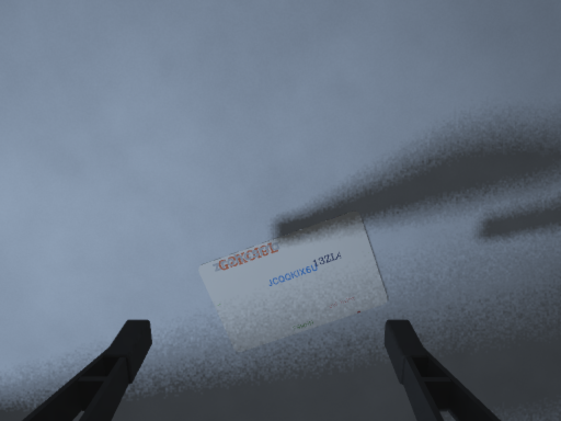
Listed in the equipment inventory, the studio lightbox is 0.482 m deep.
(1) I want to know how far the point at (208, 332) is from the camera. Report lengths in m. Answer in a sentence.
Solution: The camera is separated from the point at (208, 332) by 0.22 m.
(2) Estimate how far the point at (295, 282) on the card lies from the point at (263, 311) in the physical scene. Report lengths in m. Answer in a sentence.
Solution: The point at (295, 282) on the card and the point at (263, 311) are 0.024 m apart.
